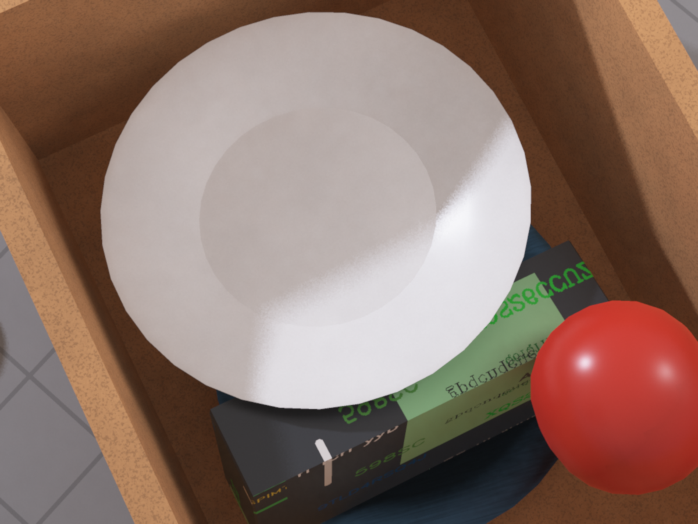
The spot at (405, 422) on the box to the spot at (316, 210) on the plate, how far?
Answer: The Euclidean distance from the spot at (405, 422) on the box to the spot at (316, 210) on the plate measures 0.101 m.
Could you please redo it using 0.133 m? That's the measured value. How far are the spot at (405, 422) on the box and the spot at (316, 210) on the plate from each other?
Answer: From the spot at (405, 422) on the box to the spot at (316, 210) on the plate it is 0.133 m.
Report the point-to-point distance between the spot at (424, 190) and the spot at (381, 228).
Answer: The straight-line distance between the spot at (424, 190) and the spot at (381, 228) is 0.034 m.
